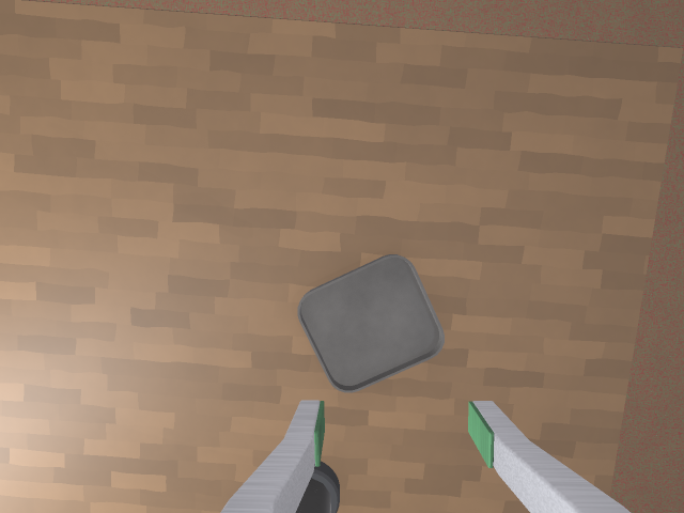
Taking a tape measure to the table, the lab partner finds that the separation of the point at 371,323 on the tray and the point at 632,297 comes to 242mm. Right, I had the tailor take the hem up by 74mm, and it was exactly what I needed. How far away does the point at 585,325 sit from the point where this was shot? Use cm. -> The depth is 28.4 cm.
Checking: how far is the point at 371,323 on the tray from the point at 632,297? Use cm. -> 24.2 cm
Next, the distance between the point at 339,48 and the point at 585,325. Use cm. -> Straight line: 33.5 cm.
